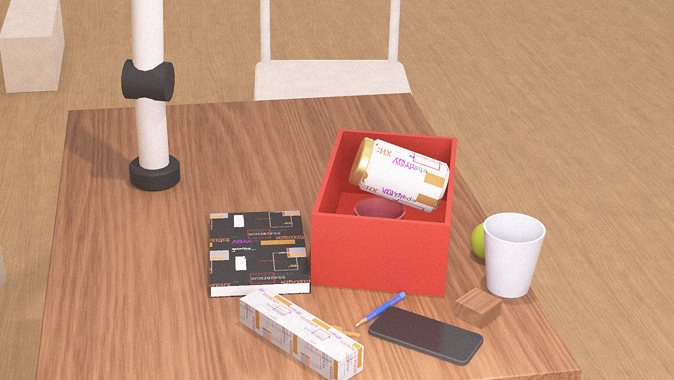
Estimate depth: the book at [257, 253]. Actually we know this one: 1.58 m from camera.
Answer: No need to estimate: it's 1.58 m.
